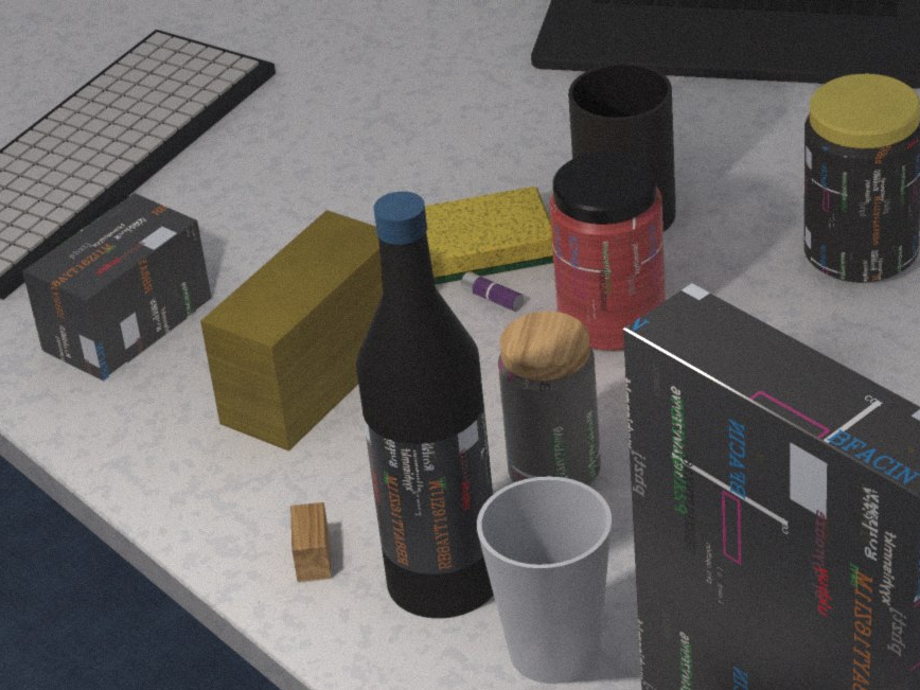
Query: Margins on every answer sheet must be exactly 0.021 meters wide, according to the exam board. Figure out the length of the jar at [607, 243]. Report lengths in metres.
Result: 0.14 meters
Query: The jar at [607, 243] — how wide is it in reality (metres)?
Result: 0.08 meters
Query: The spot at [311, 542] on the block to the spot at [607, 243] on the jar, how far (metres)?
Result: 0.31 meters
